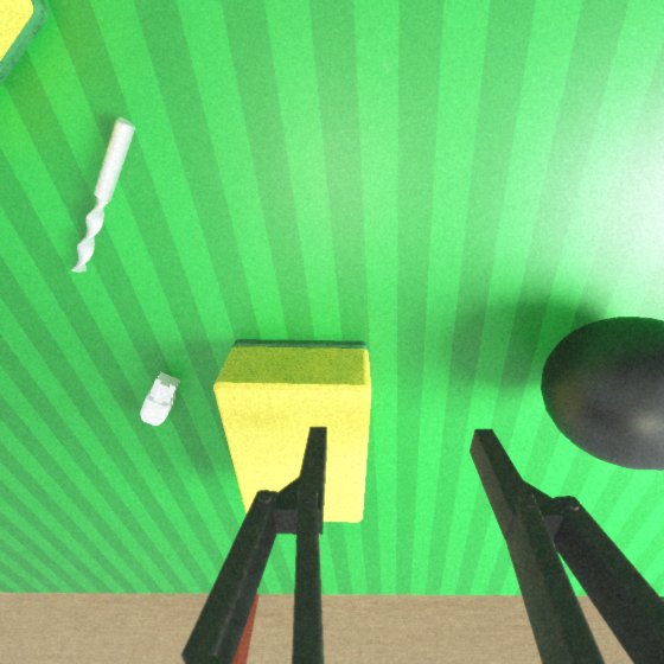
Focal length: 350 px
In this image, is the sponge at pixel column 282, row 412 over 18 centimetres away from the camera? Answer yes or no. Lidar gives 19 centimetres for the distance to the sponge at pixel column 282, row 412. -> Yes.
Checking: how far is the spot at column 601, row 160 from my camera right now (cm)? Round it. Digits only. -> 16
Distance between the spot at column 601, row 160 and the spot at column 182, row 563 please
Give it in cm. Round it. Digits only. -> 50
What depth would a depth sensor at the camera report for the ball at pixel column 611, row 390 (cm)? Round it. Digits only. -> 15
